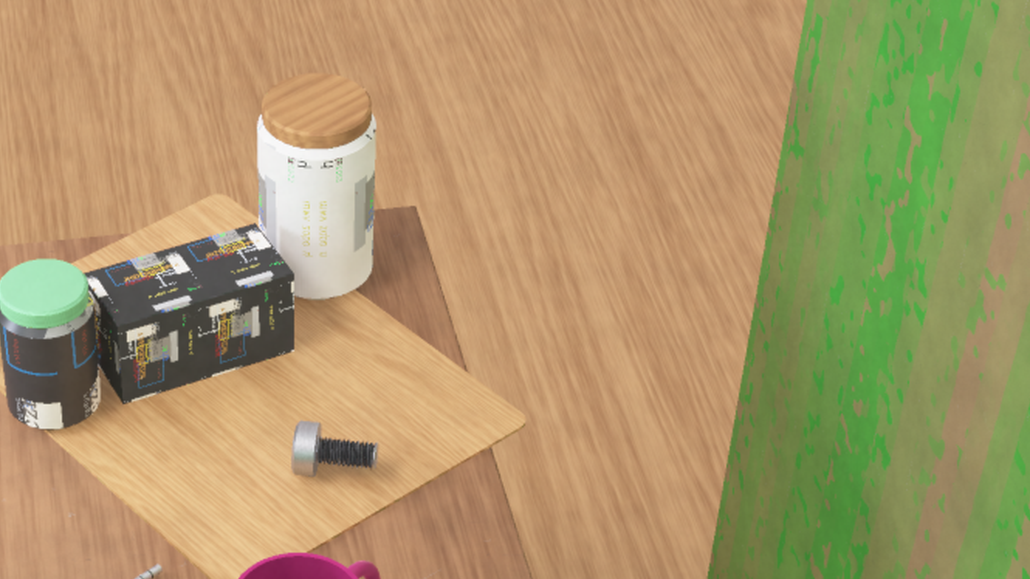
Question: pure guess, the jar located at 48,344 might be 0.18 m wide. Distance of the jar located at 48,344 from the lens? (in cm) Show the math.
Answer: True span ≈ 6.5 cm
Opposite edges: (1, 348), (95, 340)
Span in the image = √((95 - 1)² + (348 - 340)²) = 94 px
Focal length ≈ 2310 px
Depth = focal length × true span / span in the image = 2310 × 6.5 / 94 = 159.7 cm
